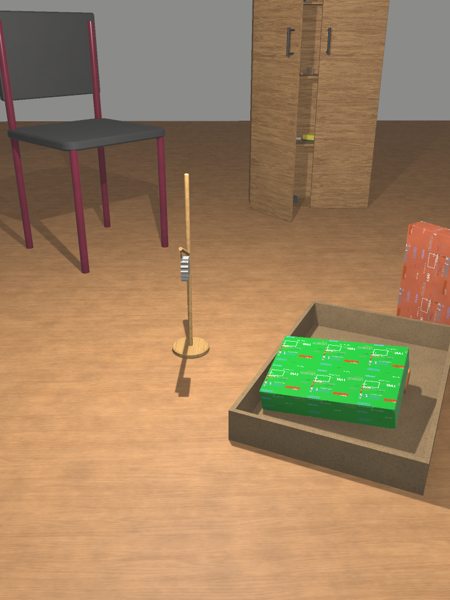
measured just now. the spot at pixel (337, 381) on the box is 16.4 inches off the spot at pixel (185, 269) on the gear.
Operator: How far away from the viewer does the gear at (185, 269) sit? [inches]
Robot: 51.2 inches
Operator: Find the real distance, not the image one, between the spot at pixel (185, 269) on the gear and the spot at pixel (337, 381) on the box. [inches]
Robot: 16.4 inches
